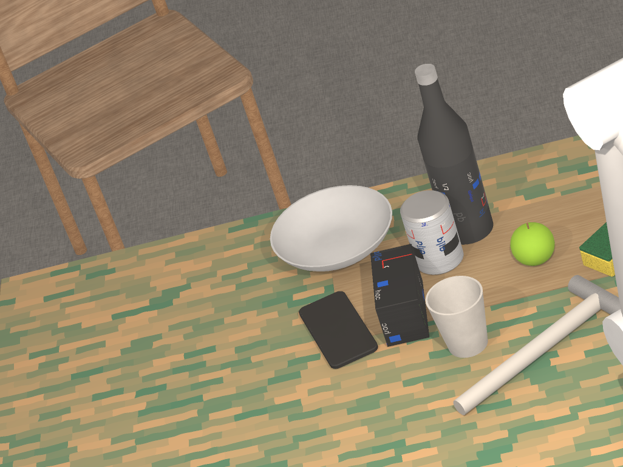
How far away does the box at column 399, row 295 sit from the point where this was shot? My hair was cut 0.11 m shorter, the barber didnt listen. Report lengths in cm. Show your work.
Real size ~ 7.3 cm
Opposite edges: (374, 300), (423, 289)
Size in pixels = sqrt((423 - 374)**2 + (300 - 289)**2) = 50 px
Focal length ~ 2100 px
Depth = focal length * real size / size in pixels = 2100 * 7.3 / 50 = 306.6 cm
